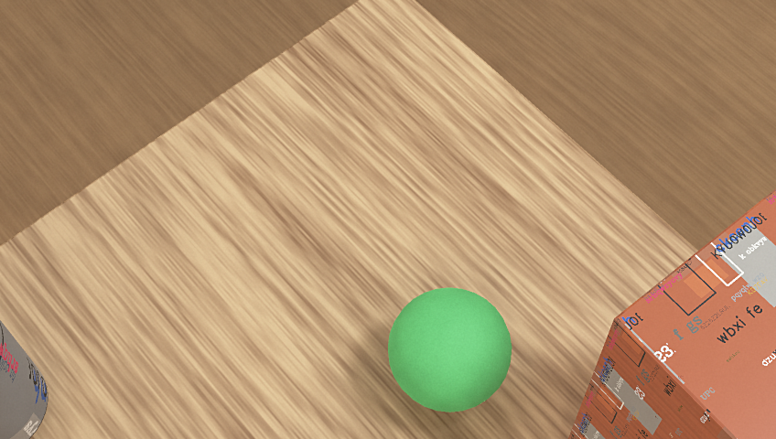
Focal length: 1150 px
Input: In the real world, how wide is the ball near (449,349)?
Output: 2.2 in.
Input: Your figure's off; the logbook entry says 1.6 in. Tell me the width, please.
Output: 1.6 in.
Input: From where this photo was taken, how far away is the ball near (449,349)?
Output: 14.5 in.
